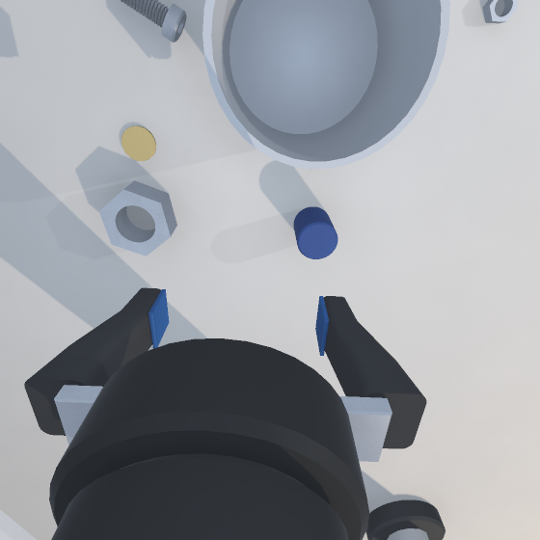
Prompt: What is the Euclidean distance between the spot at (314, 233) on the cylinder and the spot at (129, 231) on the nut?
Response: 4.7 in.

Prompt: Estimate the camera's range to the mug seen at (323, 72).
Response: 7.7 in.

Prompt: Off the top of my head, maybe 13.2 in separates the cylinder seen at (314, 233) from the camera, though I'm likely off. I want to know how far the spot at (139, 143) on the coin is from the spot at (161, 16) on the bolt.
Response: 2.6 in.

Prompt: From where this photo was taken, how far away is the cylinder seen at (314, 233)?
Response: 8.4 in.

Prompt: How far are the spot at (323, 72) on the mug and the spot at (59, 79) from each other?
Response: 5.8 in.

